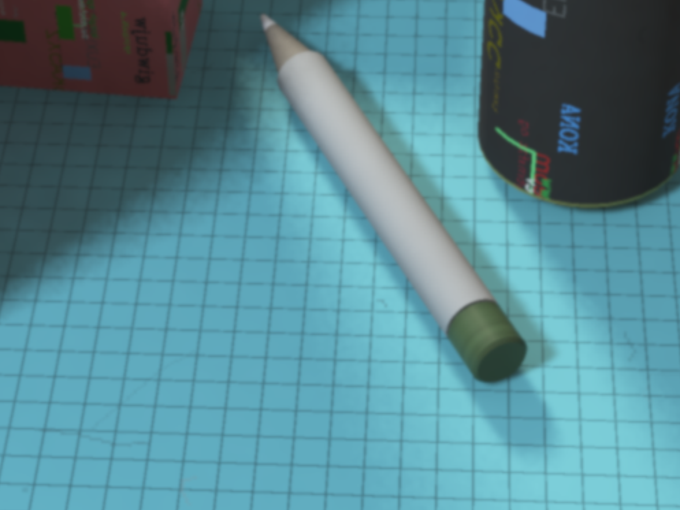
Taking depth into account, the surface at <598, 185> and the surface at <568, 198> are 0.9 cm apart.
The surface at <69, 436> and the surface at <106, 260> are 5.7 cm apart.
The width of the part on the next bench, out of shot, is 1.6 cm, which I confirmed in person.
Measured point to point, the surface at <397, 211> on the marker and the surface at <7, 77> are 12 cm apart.
